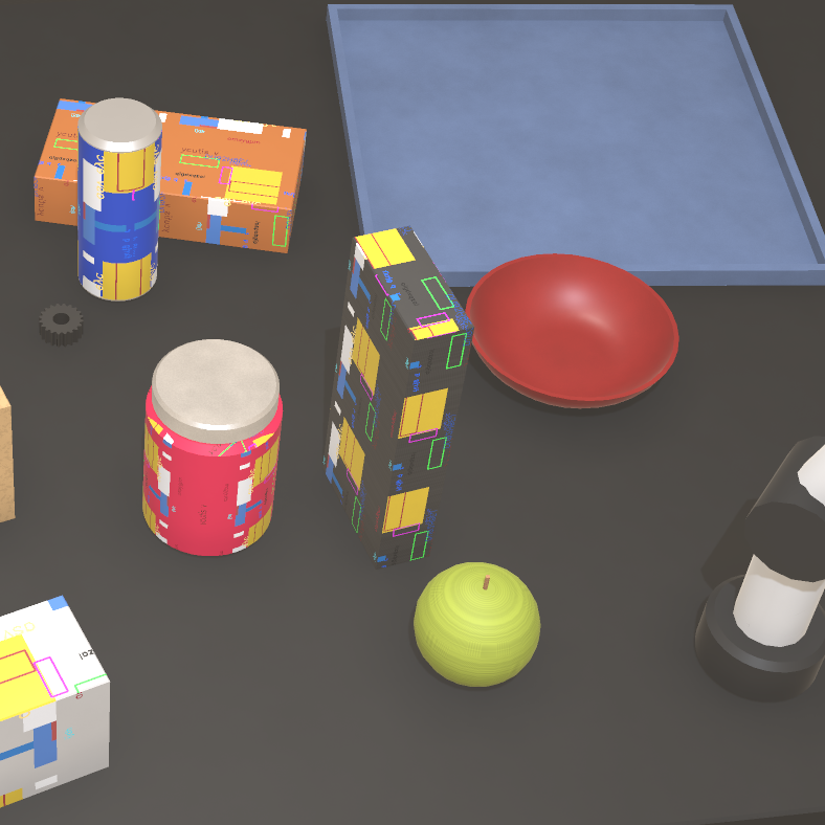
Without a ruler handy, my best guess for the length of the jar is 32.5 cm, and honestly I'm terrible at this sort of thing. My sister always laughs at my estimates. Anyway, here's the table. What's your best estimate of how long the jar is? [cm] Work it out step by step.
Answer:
Depth: about 115.5 cm
Endpoints: (208, 555), (216, 339)
Size in the image = sqrt((216 - 208)^2 + (555 - 339)^2) = 216 px
Focal length: about 2000 px
Real size = depth * size in the image / focal length = 115.5 * 216 / 2000 = 12.5 cm
